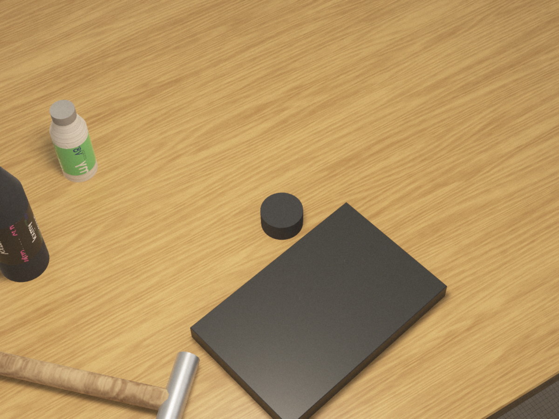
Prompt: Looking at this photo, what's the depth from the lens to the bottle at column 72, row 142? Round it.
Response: 121 cm

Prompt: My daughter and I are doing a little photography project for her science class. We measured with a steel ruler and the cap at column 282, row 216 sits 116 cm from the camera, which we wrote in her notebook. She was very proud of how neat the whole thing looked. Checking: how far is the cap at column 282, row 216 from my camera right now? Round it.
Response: 116 cm

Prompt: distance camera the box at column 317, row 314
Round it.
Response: 109 cm

